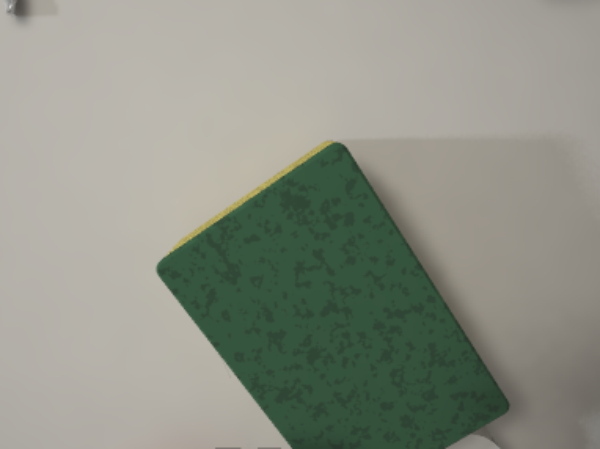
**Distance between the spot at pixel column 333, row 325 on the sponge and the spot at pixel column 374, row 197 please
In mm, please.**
42 mm

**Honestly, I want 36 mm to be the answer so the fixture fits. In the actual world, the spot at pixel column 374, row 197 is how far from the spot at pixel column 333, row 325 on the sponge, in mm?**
42 mm

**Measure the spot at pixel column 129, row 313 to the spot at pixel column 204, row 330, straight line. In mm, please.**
51 mm

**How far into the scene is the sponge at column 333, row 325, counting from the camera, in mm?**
160 mm

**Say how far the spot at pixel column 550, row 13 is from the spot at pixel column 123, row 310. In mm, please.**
187 mm

